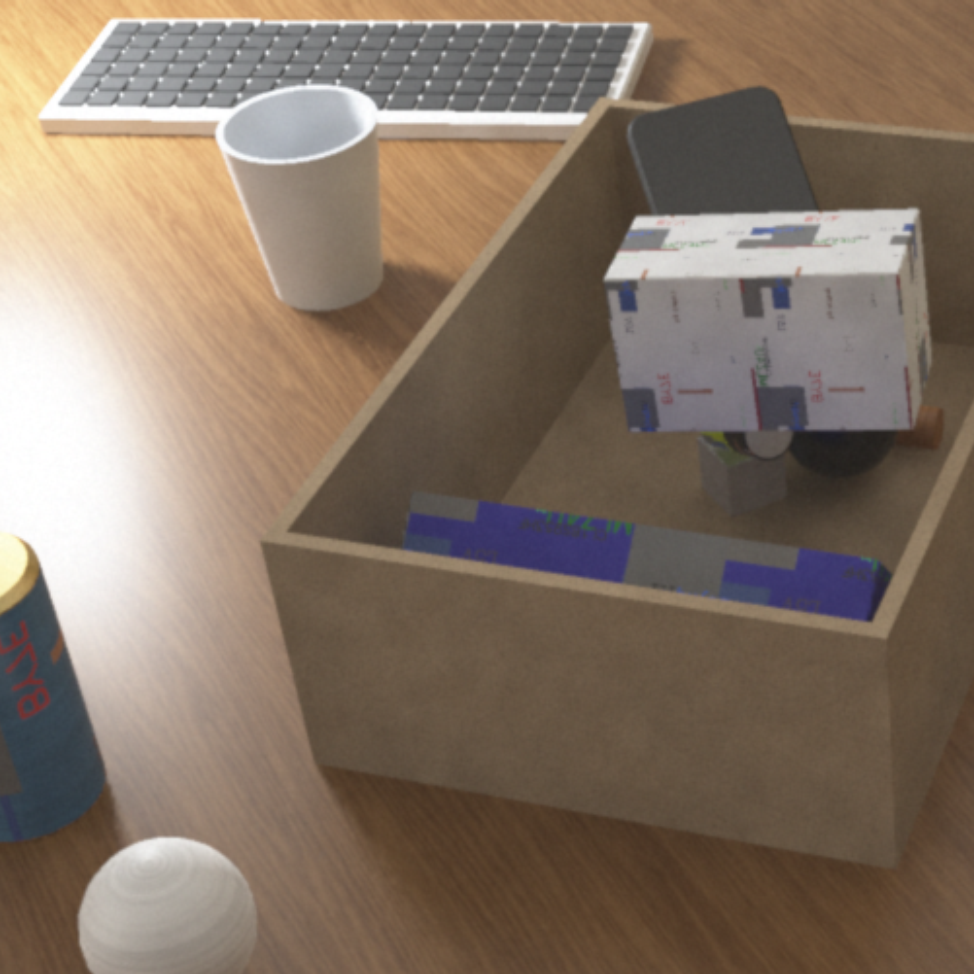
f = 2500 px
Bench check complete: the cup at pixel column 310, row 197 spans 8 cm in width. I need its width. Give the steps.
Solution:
Physical span ≈ 8.0 cm (given)
Answer: 8.0 cm
